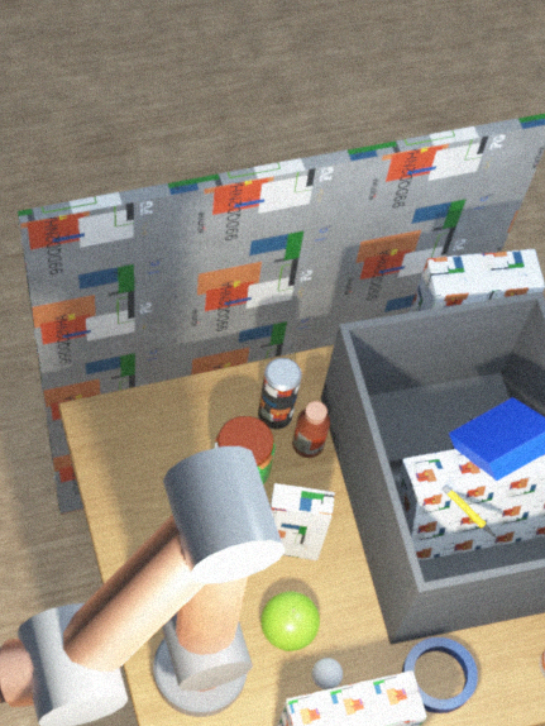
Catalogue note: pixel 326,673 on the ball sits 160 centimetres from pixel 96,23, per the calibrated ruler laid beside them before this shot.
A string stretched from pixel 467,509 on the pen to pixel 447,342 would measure 23 centimetres.
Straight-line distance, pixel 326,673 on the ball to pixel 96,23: 160 centimetres.
